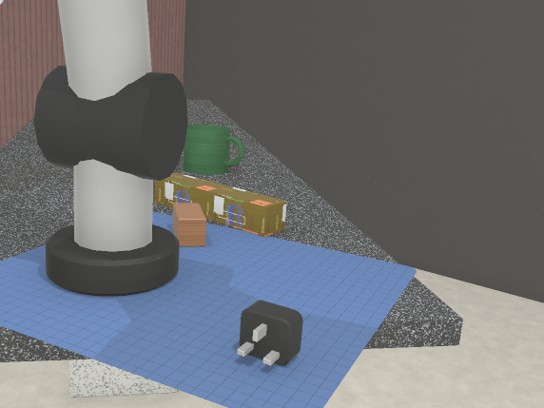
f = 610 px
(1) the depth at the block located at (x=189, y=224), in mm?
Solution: 691 millimetres from the camera.
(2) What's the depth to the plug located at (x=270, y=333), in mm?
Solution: Depth: 457 millimetres.
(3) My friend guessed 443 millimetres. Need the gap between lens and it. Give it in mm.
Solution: 457 millimetres, roughly.
